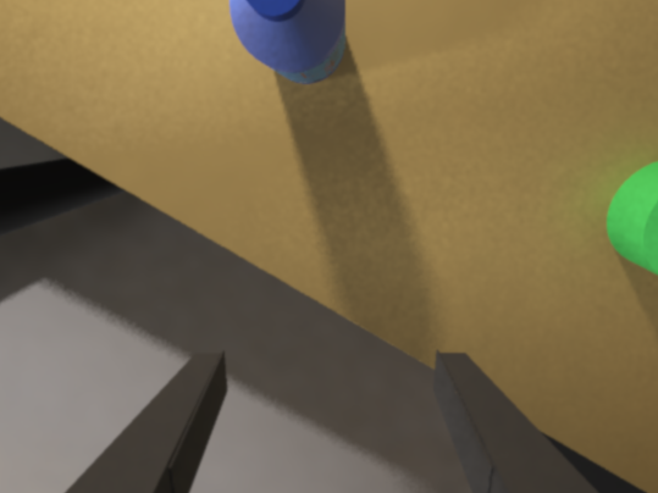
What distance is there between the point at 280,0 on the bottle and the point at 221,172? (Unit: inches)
8.4 in
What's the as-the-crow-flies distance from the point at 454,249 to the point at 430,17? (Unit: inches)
8.2 in
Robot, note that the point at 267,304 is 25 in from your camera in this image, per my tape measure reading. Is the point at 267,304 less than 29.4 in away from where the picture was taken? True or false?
true
